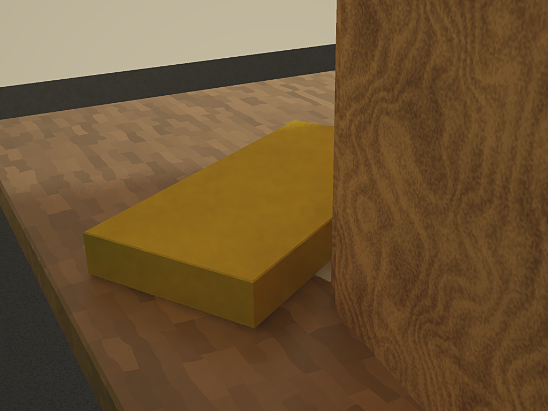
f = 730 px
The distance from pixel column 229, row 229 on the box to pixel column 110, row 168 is 21.3 cm.
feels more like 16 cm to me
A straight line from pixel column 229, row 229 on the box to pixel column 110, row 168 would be 21.3 cm long.
